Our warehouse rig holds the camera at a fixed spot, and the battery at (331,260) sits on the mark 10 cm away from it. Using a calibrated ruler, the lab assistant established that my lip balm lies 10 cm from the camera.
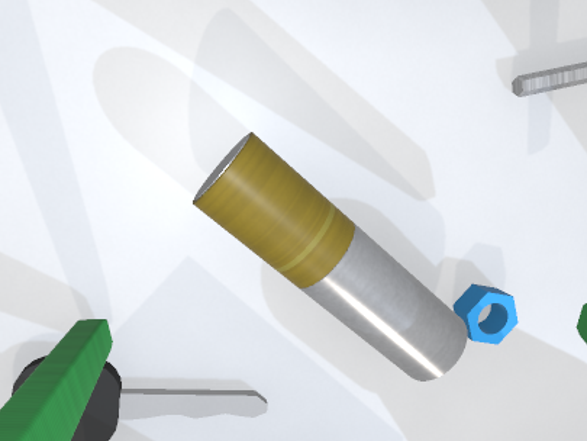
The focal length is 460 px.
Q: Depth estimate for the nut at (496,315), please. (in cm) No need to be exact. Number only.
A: 13
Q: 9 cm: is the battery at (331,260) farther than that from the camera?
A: yes
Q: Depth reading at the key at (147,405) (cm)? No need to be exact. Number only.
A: 12
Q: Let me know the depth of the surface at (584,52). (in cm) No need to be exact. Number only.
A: 13
